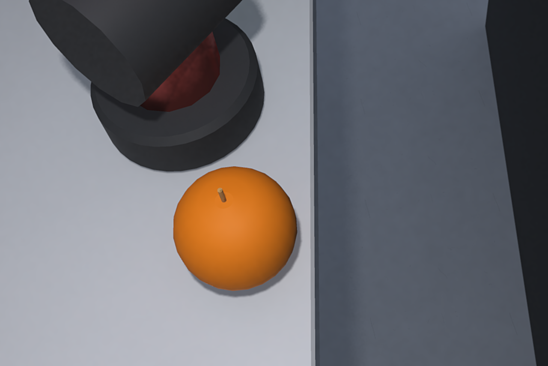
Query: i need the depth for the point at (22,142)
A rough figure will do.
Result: 50 cm.
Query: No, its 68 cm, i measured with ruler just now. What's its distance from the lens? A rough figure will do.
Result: 68 cm.
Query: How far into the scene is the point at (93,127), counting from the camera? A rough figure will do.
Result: 68 cm.
